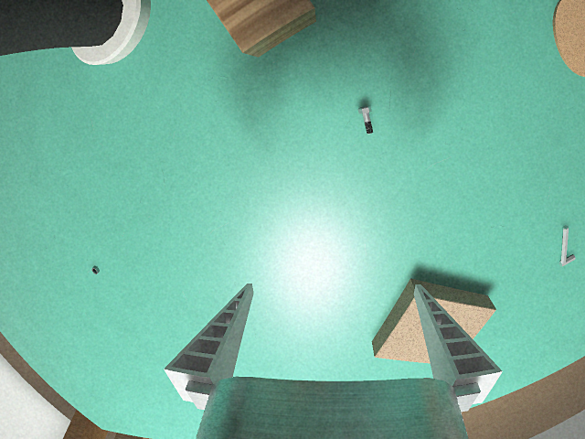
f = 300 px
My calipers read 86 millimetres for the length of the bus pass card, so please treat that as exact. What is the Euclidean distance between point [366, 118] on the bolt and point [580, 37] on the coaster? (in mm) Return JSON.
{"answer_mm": 252}
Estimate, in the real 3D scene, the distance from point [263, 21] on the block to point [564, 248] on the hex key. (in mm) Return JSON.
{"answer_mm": 402}
